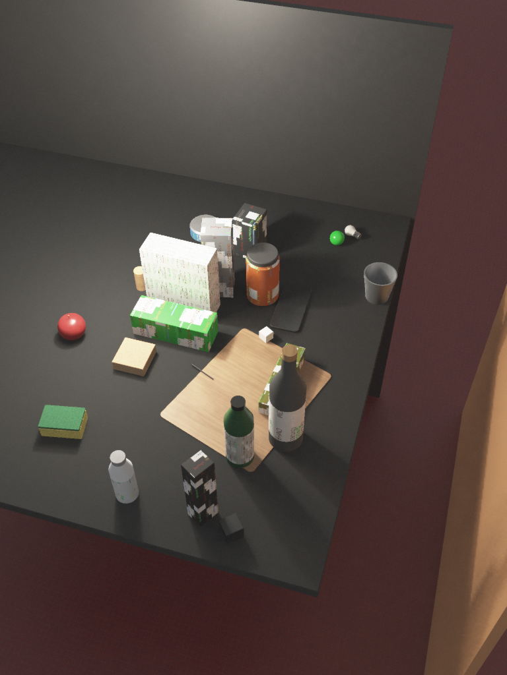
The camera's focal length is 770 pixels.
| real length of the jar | 0.16m |
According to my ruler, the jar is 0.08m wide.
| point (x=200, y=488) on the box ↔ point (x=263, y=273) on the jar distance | 0.62m |
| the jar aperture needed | 0.08m |
